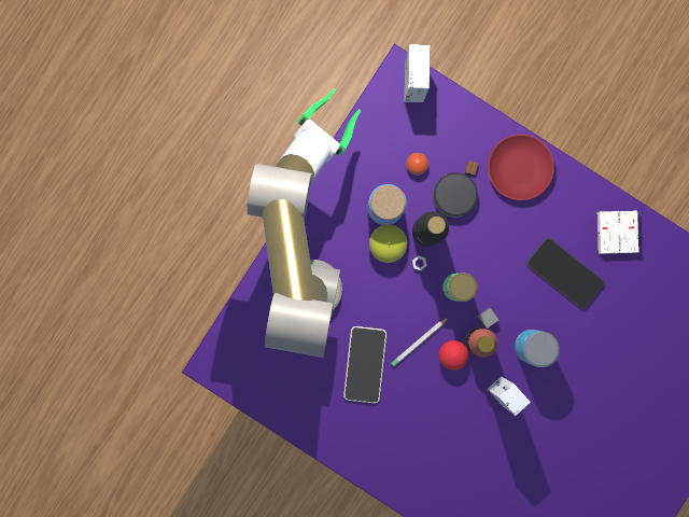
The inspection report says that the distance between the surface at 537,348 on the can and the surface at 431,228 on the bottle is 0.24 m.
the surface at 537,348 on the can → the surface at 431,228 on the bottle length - 0.24 m
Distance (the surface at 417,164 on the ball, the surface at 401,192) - 0.09 m
